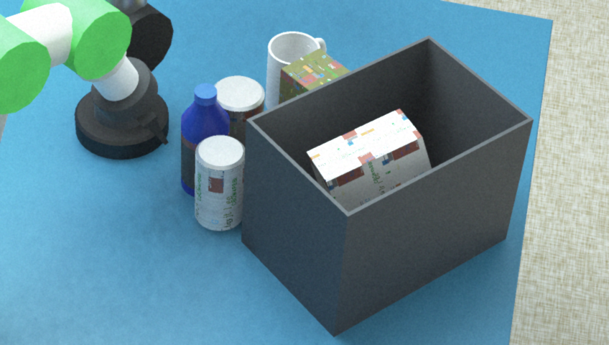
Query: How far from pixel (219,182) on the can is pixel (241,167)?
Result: Somewhere around 0.03m.
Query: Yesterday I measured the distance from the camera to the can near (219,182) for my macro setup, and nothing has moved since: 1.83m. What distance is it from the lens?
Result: The camera is 1.83m from the can near (219,182).
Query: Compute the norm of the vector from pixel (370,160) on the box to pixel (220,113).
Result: Straight line: 0.25m.
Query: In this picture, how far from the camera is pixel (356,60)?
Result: That's 2.18m.
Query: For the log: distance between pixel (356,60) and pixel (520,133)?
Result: Straight line: 0.47m.
